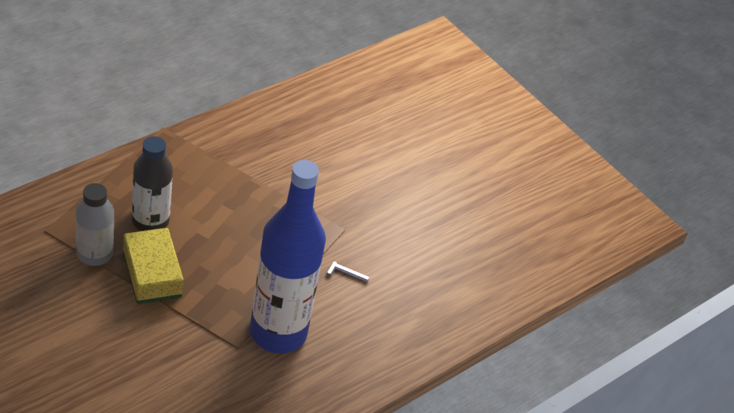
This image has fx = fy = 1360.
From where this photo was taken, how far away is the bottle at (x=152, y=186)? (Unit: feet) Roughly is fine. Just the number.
6

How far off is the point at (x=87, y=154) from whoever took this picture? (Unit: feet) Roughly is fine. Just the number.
9

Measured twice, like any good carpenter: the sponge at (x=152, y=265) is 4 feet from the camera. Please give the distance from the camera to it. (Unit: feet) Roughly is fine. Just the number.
4

